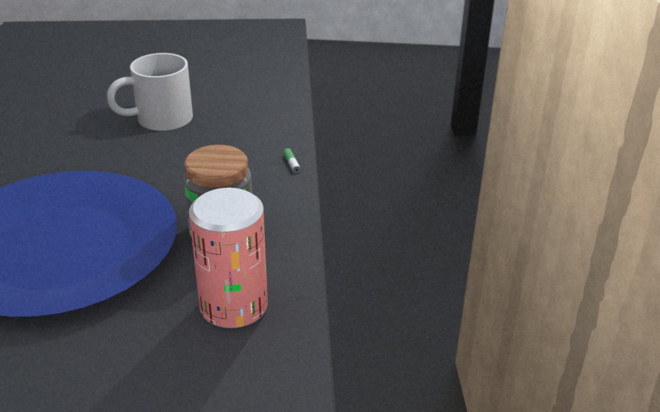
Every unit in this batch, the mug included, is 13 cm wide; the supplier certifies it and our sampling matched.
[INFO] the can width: 7.7 cm.
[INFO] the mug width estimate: 13 cm.
